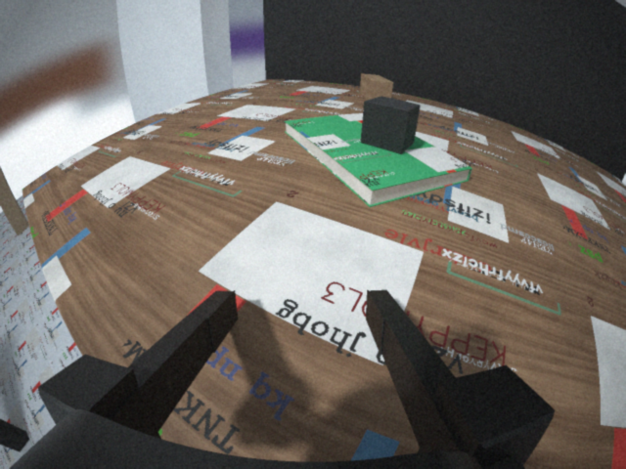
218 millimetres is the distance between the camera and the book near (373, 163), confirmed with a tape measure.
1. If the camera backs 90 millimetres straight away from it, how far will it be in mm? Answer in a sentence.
That comes to 308 millimetres.
